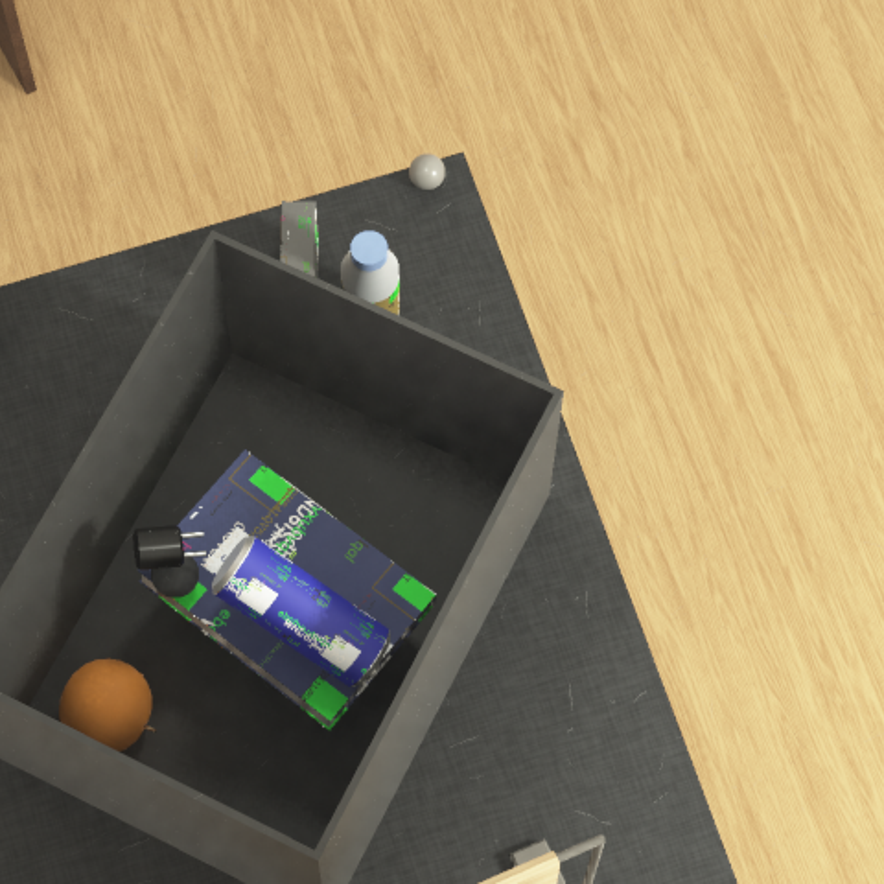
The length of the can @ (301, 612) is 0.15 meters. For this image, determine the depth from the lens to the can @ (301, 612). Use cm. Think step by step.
Real size ≈ 15.0 cm (given)
Opposite edges: (227, 560), (377, 663)
Size in the image = √((377 - 227)² + (663 - 560)²) = 182 px
Focal length ≈ 2620 px
Distance from the camera = focal length × real size / size in the image = 2620 × 15.0 / 182 = 215.9 cm
